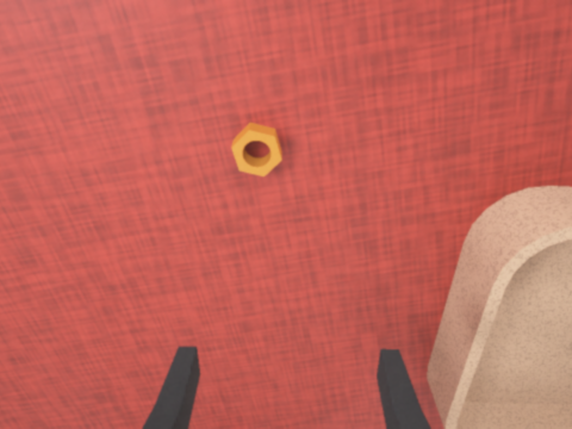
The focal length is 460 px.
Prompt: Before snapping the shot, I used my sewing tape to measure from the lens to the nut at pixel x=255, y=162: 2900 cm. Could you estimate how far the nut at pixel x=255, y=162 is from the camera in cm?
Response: About 20.5 cm, going by the photo. Is 2900 cm a typo?

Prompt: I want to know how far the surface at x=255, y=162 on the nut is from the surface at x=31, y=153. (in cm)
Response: 10.1 cm.

